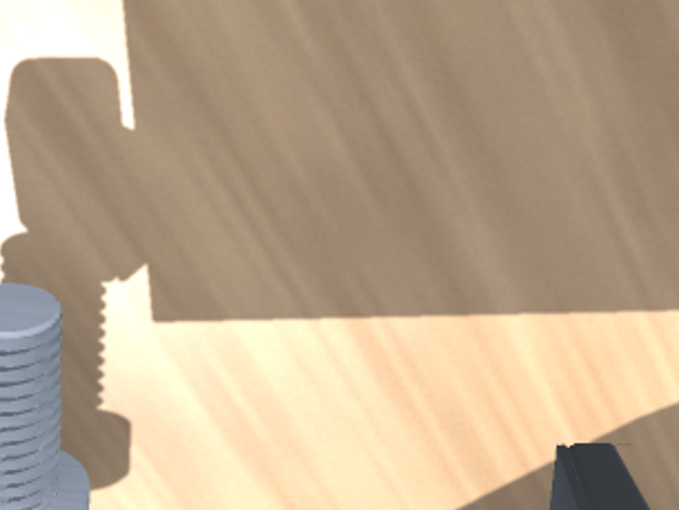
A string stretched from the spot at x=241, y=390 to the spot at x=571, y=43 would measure 3 inches.
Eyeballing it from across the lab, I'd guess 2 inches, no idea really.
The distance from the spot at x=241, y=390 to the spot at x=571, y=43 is 3 inches.
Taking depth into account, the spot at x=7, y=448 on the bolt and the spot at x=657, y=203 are 4 inches apart.
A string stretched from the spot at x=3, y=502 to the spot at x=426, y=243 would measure 3 inches.
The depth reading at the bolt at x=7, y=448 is 6 inches.
